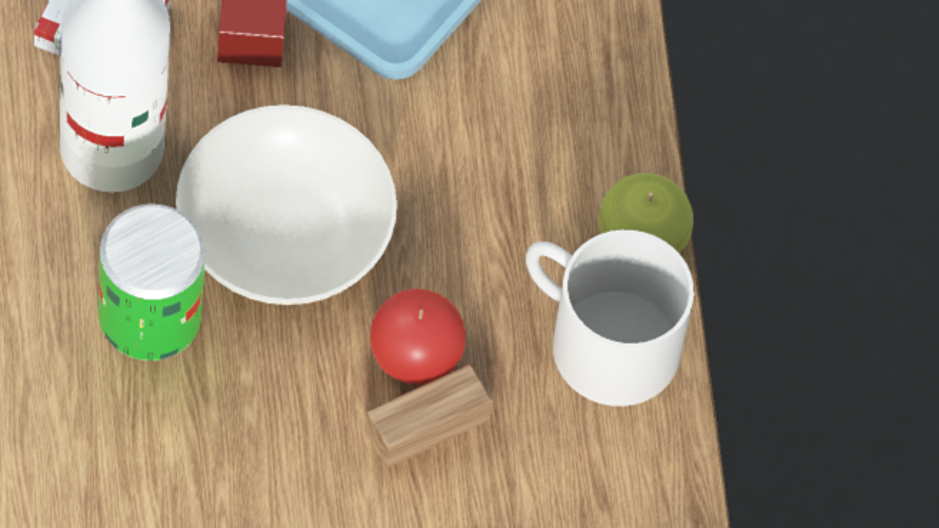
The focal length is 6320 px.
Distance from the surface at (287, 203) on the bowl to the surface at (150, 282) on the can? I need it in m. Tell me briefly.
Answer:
Roughly 0.19 m.
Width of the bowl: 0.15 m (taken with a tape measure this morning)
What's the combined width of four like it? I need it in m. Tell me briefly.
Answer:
That would be 0.6 m.
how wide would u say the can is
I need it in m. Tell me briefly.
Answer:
0.08 m
